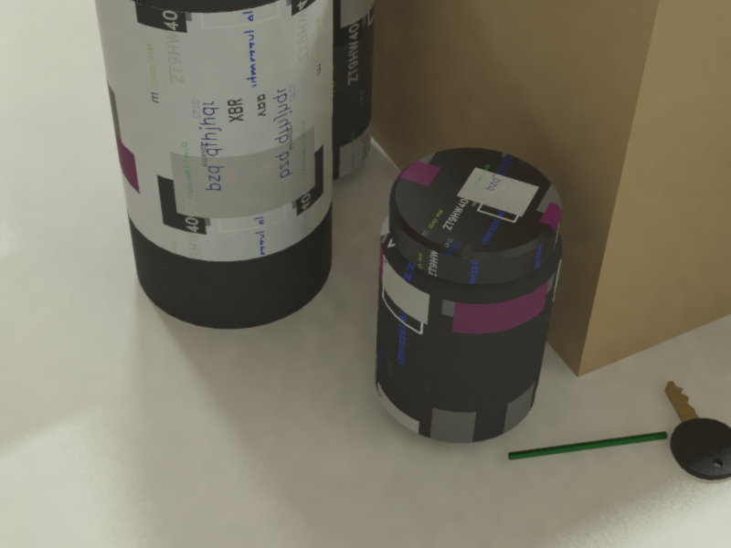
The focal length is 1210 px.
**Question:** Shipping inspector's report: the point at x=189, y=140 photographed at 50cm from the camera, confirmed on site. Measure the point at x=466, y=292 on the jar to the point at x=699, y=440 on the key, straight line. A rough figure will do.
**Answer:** It comes to 14cm.

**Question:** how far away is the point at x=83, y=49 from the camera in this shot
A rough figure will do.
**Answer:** The depth is 75cm.

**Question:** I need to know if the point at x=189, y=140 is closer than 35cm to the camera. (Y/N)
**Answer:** N.

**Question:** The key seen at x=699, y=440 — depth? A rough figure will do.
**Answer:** 53cm from the camera.

